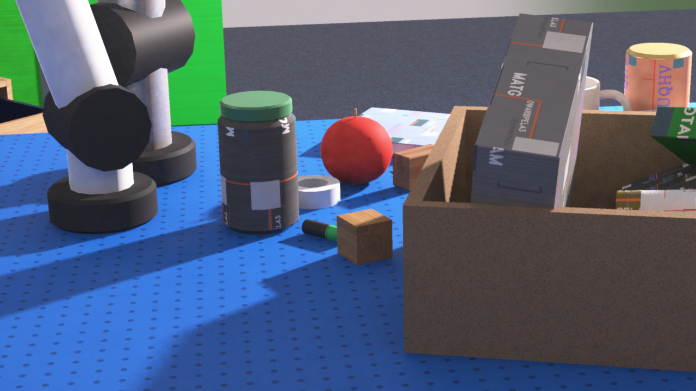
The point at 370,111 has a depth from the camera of 66.4 inches.
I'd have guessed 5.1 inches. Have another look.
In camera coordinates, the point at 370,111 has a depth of 66.4 inches.
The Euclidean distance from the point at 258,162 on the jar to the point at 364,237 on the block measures 5.3 inches.
